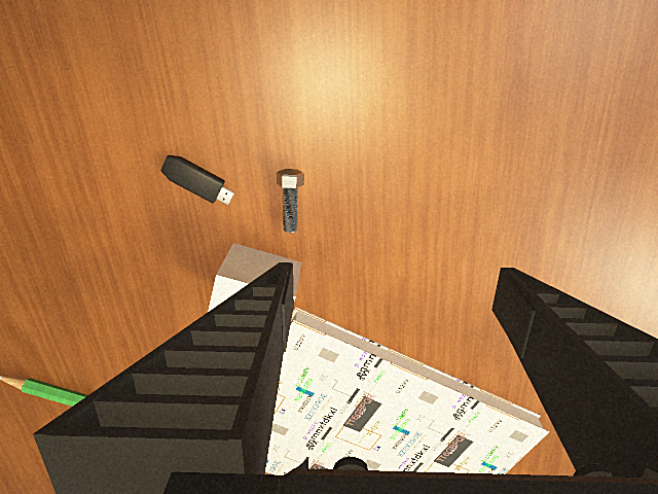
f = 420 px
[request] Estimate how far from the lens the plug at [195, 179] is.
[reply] 21.9 centimeters
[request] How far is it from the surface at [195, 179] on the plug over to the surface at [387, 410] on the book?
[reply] 18.5 centimeters
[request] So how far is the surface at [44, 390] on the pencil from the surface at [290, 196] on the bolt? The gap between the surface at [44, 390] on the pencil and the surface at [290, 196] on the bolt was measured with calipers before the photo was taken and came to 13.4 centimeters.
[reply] 13.4 centimeters
